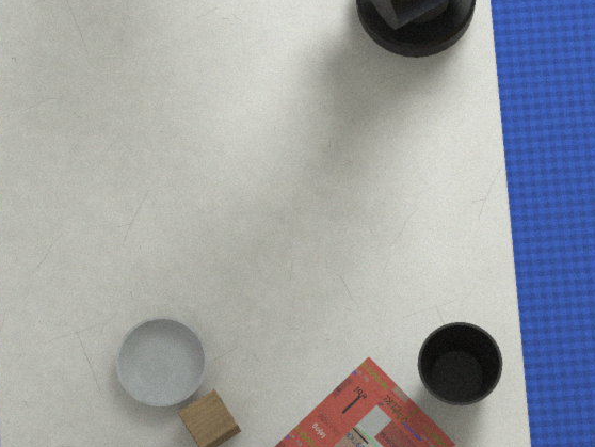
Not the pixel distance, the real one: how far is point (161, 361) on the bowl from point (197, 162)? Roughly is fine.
Measured point to point, point (161, 361) on the bowl and point (197, 162) are 0.2 metres apart.
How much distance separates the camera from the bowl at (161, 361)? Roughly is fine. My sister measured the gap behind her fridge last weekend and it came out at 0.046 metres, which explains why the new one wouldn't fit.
Measured from the camera, the bowl at (161, 361) is 1.9 metres away.
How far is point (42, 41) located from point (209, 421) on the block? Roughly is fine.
Taking depth into account, point (209, 421) on the block and point (42, 41) are 0.5 metres apart.
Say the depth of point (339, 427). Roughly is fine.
The depth of point (339, 427) is 1.9 metres.
